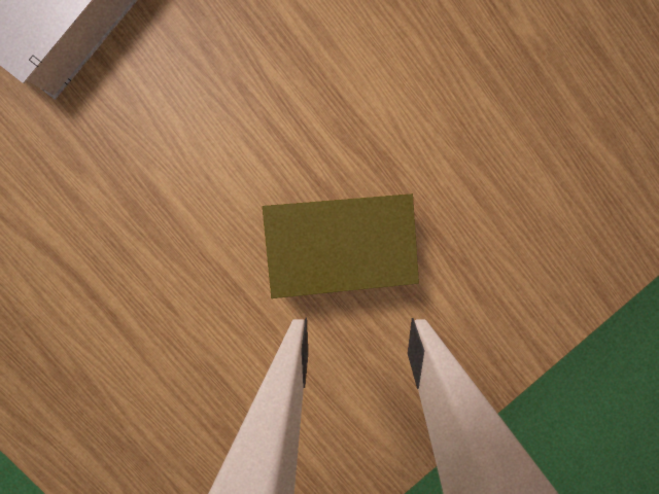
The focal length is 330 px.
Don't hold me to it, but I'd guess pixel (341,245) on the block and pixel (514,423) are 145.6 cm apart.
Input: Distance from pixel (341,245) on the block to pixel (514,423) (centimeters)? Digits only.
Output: 113.3
